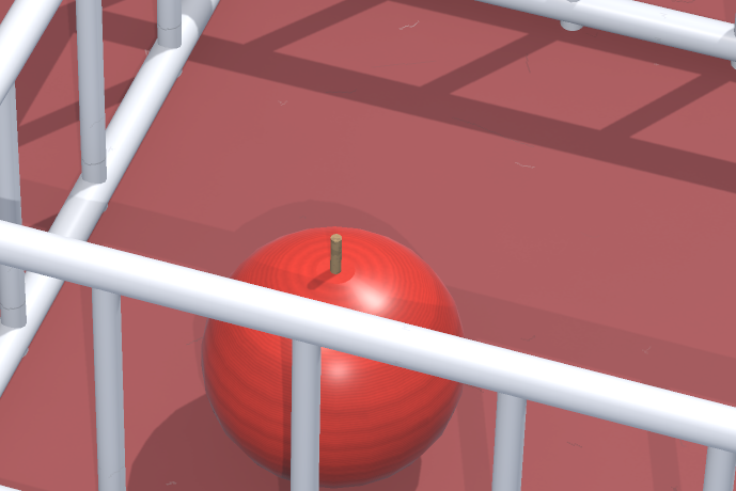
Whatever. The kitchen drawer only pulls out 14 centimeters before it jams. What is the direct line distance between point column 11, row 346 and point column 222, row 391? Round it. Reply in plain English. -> From point column 11, row 346 to point column 222, row 391 it is 7 centimeters.
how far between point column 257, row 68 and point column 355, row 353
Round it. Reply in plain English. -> The 3D distance between point column 257, row 68 and point column 355, row 353 comes to 21 centimeters.
